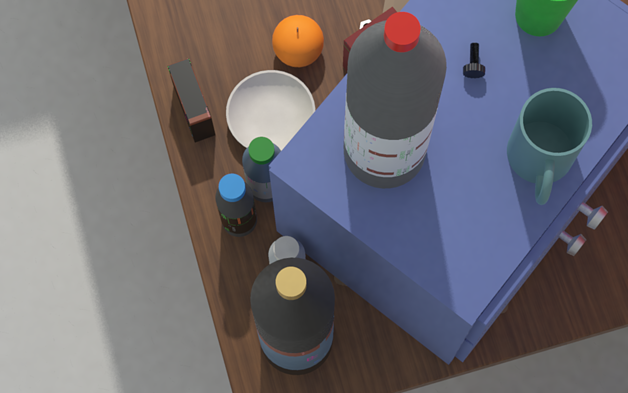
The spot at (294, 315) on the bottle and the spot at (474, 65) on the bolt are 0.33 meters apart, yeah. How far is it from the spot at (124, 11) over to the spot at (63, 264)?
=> around 0.52 meters
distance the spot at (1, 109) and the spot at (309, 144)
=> around 1.25 meters
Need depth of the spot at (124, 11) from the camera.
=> around 2.51 meters
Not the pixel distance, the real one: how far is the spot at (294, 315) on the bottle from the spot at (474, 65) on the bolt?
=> 0.33 meters
